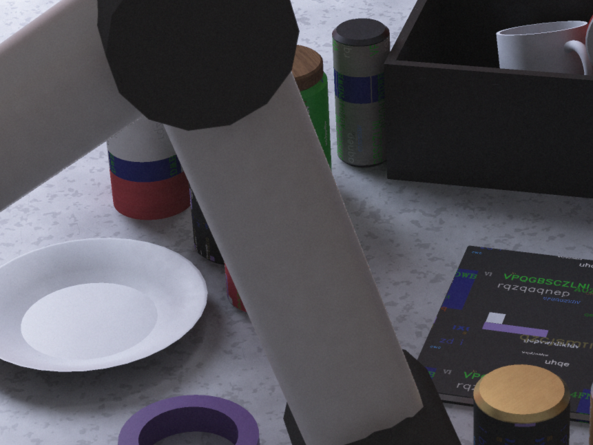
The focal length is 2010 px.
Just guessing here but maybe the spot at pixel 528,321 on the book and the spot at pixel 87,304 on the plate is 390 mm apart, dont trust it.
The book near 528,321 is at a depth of 1652 mm.
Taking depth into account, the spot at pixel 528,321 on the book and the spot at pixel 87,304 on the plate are 375 mm apart.
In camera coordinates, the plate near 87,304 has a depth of 1715 mm.
